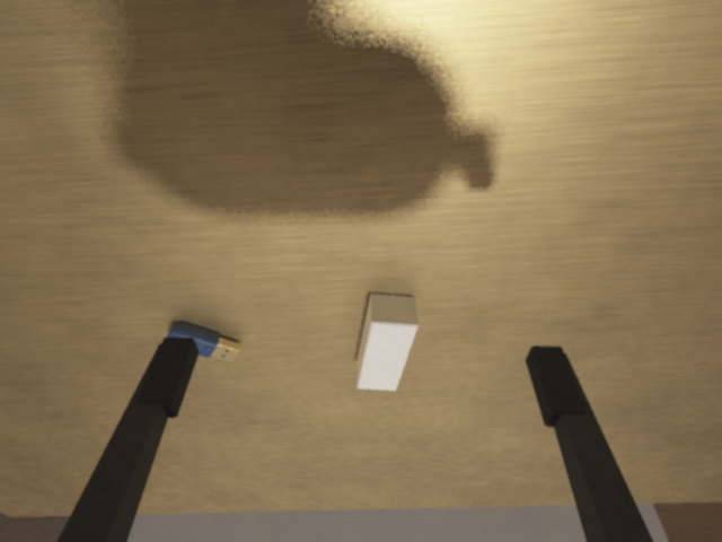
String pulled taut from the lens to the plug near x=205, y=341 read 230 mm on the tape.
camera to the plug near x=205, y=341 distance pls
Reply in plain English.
You said it's 230 mm.
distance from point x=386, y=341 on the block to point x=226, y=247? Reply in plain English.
Straight line: 84 mm.
